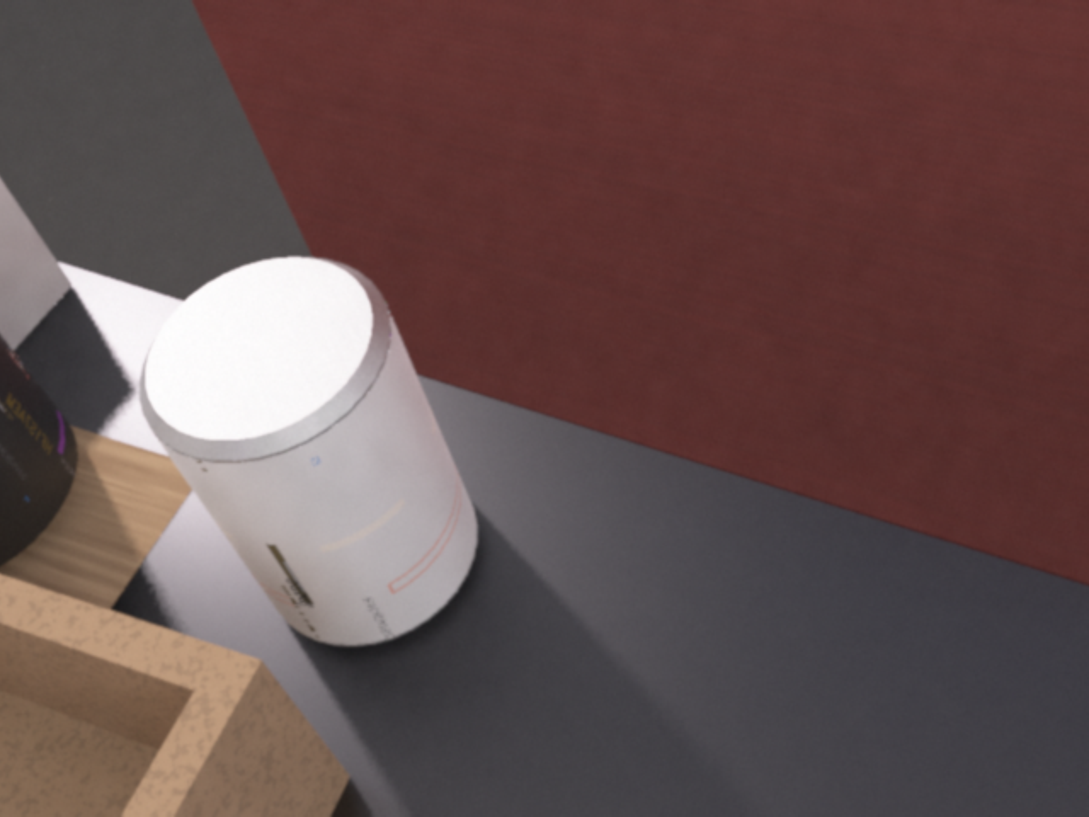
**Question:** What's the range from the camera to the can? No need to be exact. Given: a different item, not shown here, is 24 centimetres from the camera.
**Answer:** 35 centimetres

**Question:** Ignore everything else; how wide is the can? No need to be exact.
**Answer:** 7 centimetres

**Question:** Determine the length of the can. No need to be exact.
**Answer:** 12 centimetres

